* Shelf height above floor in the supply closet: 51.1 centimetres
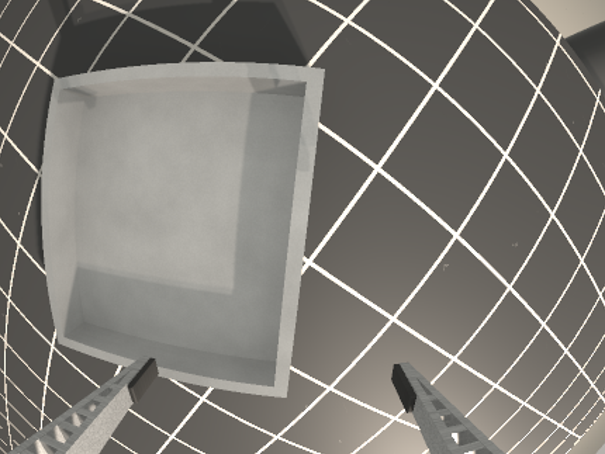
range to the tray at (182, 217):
14 centimetres
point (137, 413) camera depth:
16.4 centimetres
